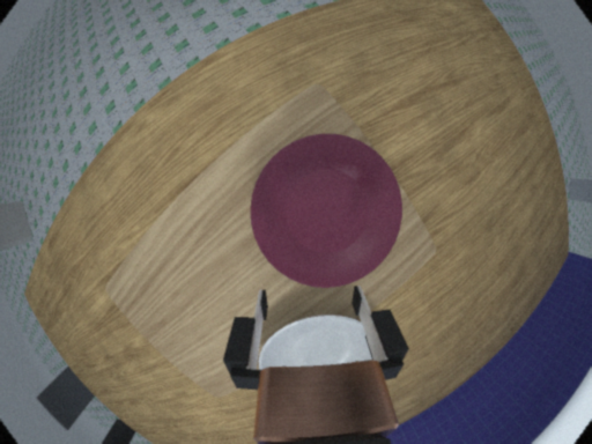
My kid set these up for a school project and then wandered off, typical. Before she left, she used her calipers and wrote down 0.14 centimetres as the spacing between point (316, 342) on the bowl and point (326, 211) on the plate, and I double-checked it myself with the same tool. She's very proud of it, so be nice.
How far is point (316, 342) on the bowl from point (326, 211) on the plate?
0.14 centimetres can't be right. It looks like about 16.5 centimetres.
